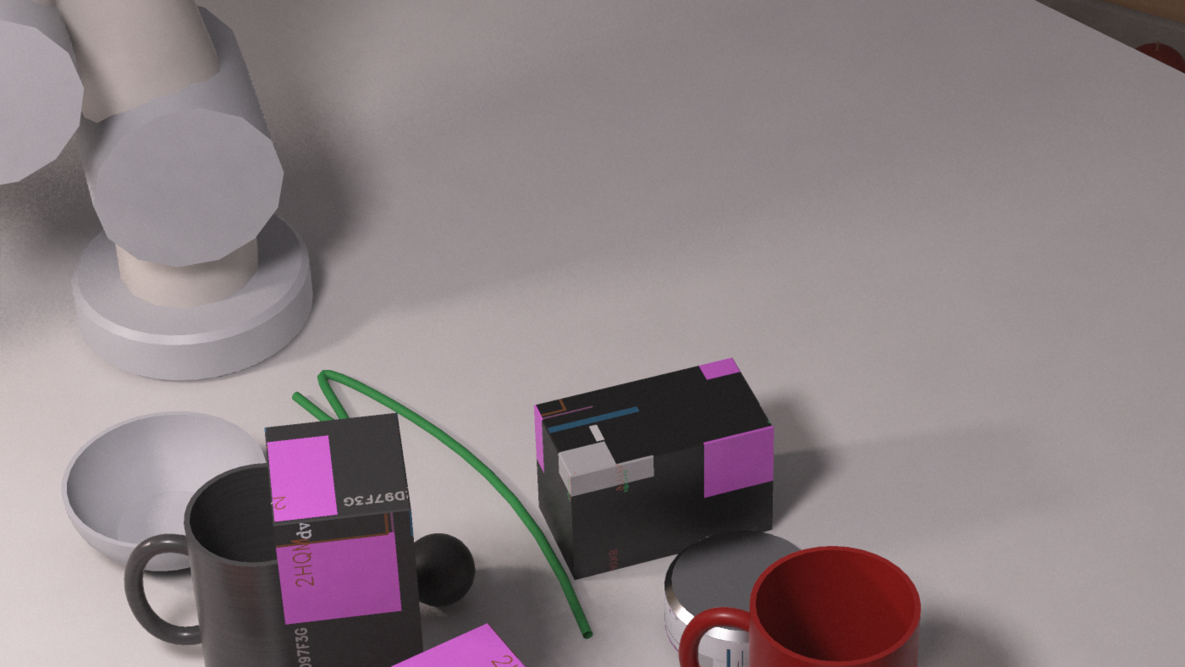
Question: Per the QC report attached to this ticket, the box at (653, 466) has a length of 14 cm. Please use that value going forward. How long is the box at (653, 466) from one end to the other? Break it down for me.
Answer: True size: about 14.0 cm (your figure)
No estimate is needed, so the answer is 14.0 cm.
